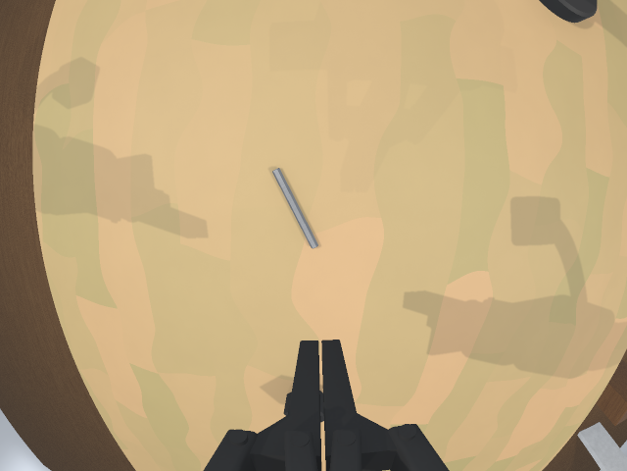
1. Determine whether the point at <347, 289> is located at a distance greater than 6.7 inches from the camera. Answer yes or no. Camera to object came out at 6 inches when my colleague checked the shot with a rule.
no
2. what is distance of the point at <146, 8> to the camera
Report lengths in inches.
4.5 inches
